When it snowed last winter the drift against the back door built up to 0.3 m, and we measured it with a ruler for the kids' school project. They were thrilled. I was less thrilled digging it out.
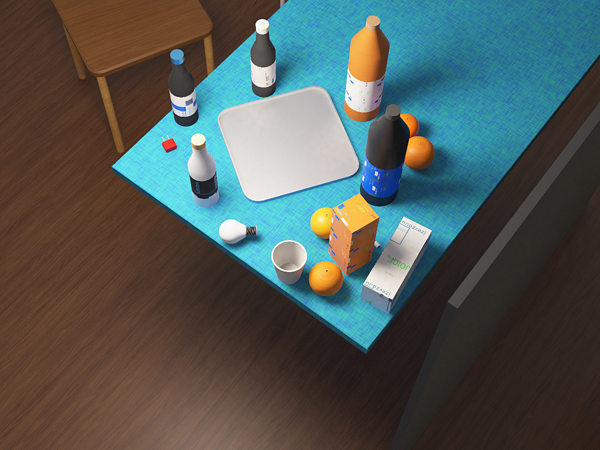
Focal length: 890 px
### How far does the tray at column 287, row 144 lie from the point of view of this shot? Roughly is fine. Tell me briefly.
It's roughly 2.1 m from the lens.

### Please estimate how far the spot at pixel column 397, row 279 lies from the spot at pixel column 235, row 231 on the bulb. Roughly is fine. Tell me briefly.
I'd say 0.4 m.

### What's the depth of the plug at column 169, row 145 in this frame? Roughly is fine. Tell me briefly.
About 2.1 m.

